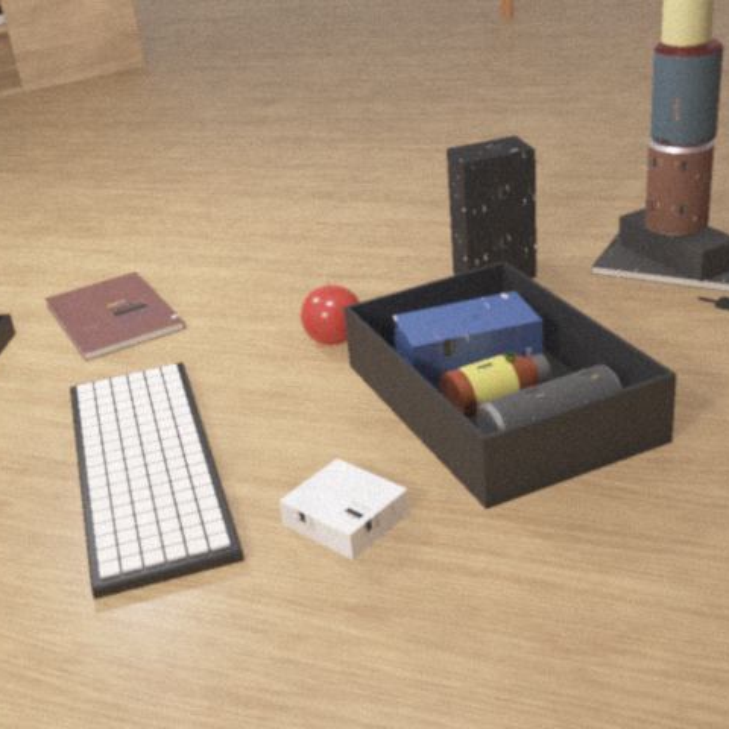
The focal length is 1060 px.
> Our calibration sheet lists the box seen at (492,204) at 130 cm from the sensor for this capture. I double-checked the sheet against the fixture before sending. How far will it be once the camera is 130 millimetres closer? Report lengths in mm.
1170 millimetres
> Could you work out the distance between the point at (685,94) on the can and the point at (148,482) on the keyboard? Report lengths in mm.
745 millimetres
